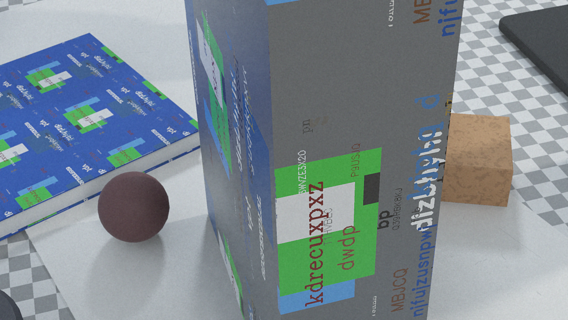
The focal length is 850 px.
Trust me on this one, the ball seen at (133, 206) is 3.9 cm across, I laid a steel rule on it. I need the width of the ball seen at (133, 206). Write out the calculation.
True size: about 3.9 cm (as stated)
No estimate is needed, so the answer is 3.9 cm.
